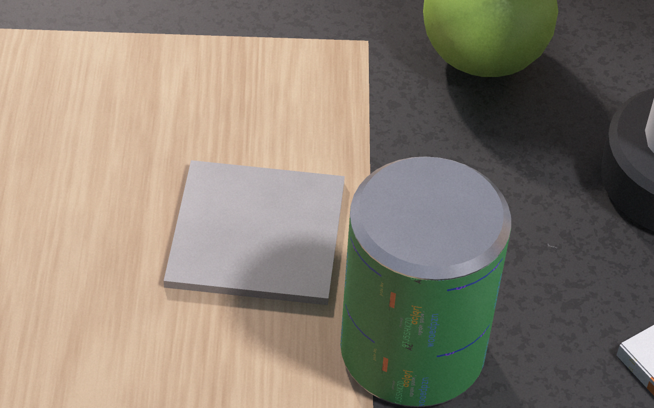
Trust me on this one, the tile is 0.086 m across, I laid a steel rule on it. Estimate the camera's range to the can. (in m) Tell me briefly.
The depth at the can is 0.666 m.
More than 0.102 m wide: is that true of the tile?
no
